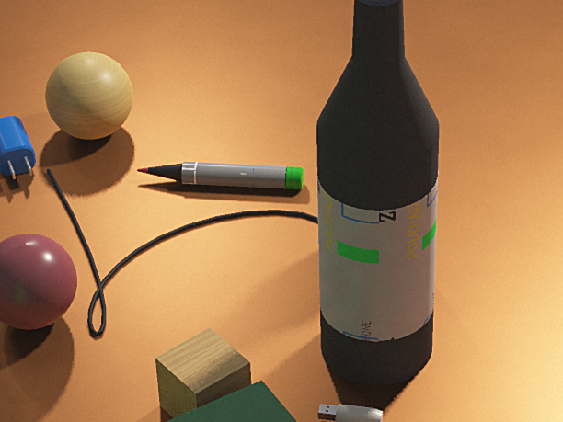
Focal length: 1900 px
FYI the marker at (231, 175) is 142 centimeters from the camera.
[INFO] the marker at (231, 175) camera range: 142 centimeters.
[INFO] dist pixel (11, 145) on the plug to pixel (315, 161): 23 centimeters.
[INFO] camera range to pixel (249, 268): 136 centimeters.
